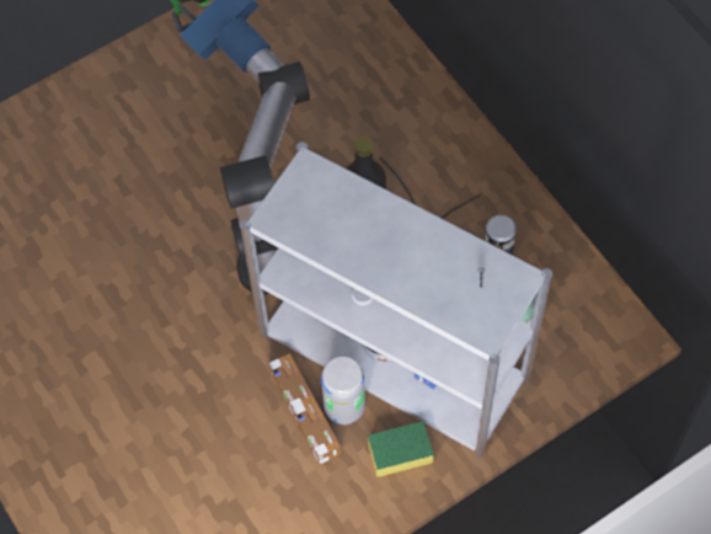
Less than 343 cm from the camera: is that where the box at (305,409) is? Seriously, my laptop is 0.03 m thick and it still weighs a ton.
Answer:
yes
